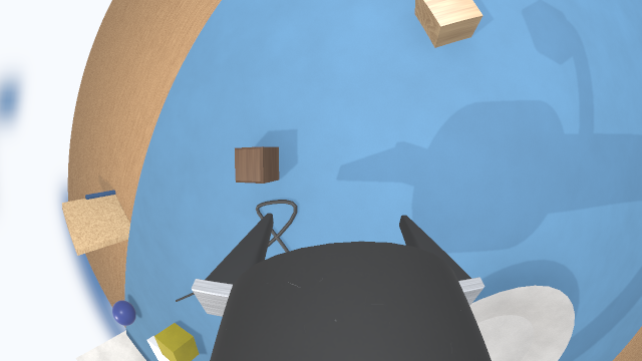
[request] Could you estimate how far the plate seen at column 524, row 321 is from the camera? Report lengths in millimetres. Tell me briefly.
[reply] Roughly 113 mm.
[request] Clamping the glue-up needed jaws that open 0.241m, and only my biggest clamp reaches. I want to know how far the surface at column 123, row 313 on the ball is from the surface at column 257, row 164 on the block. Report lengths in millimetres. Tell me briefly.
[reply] Close to 473 mm.
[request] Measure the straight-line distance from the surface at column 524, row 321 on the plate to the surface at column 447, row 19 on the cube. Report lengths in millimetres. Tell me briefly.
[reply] Roughly 225 mm.
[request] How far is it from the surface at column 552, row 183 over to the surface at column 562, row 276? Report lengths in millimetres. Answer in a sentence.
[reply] The distance is about 82 mm.
